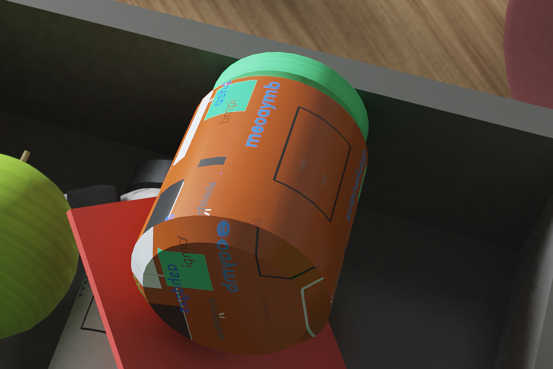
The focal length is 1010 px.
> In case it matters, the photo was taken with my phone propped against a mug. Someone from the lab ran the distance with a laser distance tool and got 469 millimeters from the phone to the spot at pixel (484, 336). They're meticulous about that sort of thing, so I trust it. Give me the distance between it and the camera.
469 millimeters
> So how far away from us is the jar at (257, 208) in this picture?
about 320 millimeters
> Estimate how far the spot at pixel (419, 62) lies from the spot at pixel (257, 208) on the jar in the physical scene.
about 238 millimeters
